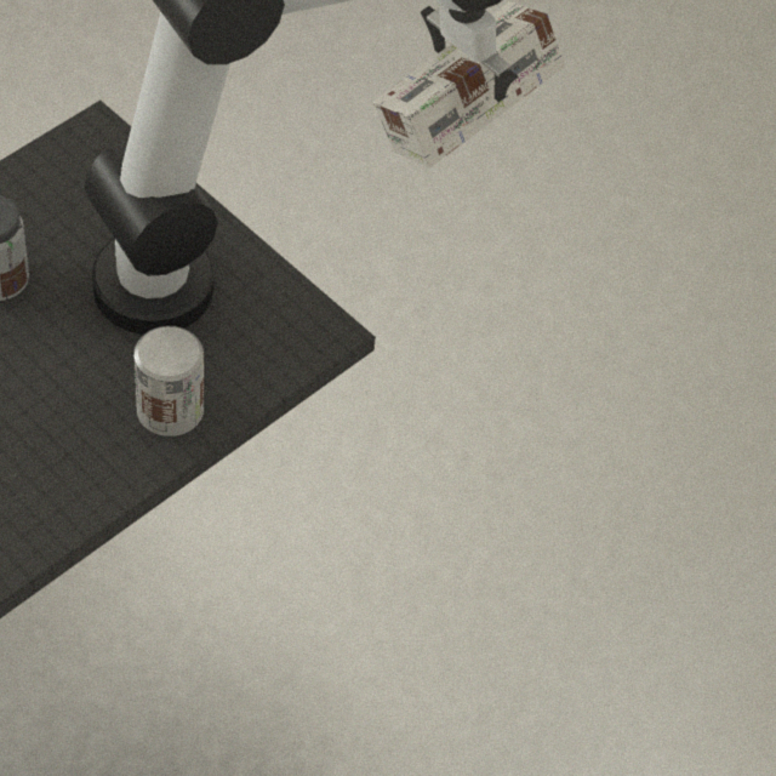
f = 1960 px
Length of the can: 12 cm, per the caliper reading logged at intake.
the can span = 12 cm.
